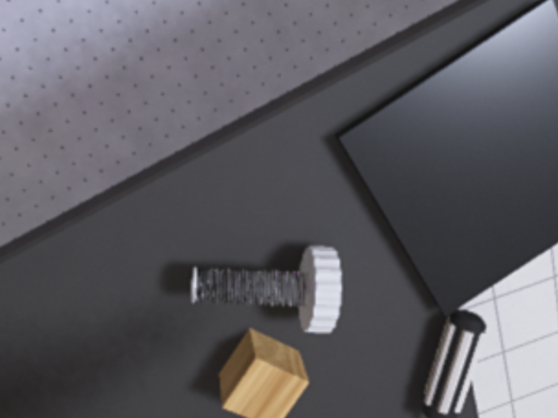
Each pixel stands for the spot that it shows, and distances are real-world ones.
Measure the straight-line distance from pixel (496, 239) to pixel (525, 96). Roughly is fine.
About 7 centimetres.

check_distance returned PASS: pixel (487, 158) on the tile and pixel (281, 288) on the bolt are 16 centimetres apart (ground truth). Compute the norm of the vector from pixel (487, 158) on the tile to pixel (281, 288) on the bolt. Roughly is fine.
I get 16 centimetres.

